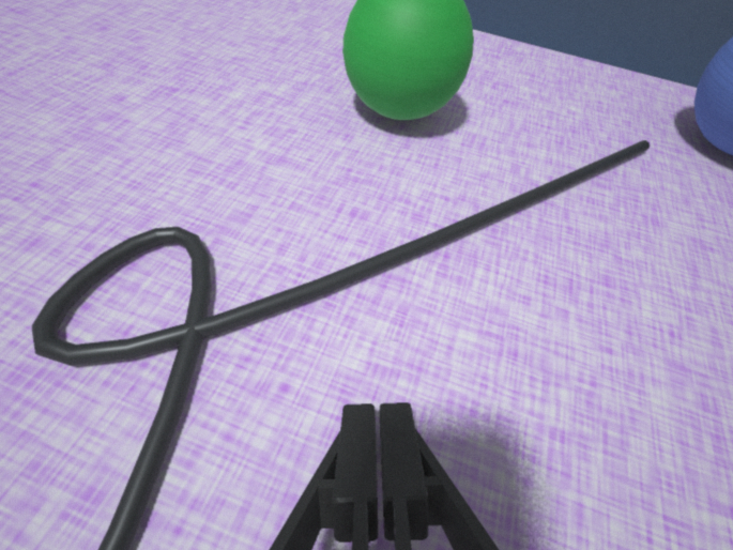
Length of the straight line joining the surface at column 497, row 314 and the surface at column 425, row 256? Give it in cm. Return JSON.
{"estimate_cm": 3.1}
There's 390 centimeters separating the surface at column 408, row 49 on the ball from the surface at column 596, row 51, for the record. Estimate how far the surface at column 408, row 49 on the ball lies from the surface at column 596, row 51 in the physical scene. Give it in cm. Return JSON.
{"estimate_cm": 390}
